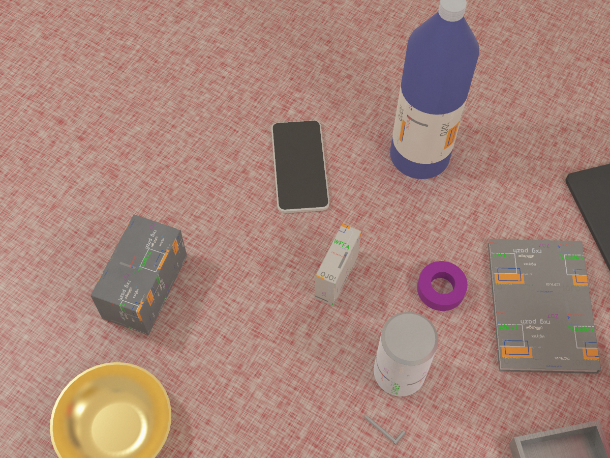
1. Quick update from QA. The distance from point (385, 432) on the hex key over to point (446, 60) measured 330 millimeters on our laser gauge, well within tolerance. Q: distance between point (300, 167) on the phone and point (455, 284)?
202 millimeters
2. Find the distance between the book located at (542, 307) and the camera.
819 millimeters
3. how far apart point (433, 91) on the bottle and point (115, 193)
341 millimeters
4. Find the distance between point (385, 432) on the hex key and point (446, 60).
330 millimeters
